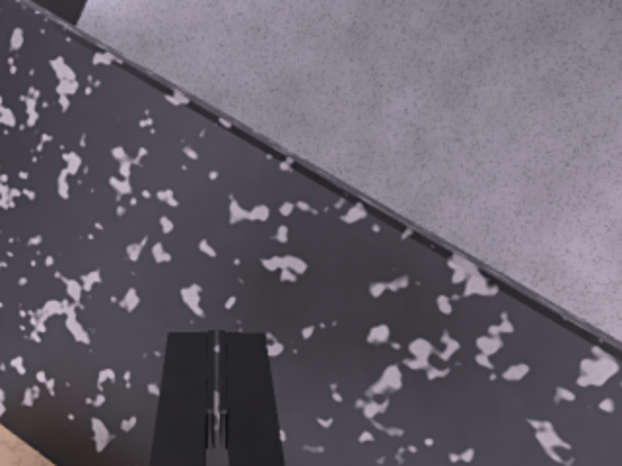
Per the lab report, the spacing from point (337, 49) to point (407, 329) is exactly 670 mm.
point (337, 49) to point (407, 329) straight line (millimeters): 670
